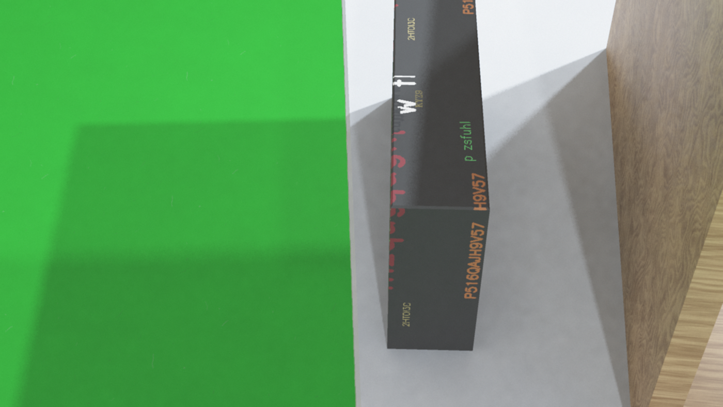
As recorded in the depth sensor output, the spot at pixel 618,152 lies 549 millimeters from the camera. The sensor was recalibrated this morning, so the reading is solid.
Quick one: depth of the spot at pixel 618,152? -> 549 millimeters
